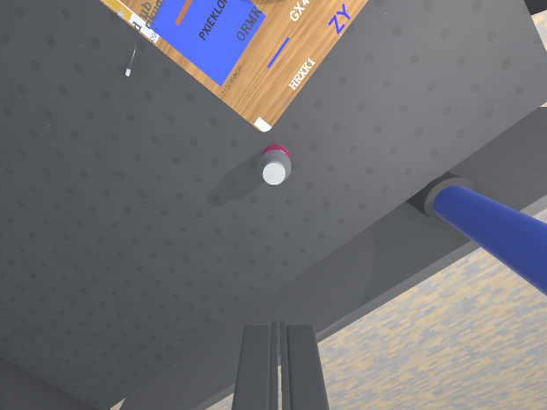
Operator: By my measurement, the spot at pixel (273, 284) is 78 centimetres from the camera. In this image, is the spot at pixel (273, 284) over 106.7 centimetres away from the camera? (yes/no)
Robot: no
